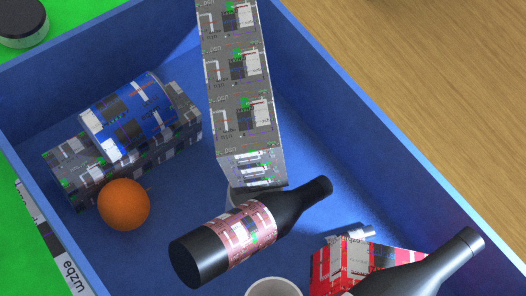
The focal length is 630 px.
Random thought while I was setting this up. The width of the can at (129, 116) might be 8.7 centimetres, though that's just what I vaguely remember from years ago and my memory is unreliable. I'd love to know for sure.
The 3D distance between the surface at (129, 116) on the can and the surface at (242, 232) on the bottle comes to 20.1 centimetres.
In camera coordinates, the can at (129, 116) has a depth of 77 centimetres.
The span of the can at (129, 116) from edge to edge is 7.2 centimetres.
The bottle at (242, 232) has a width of 5.8 centimetres.
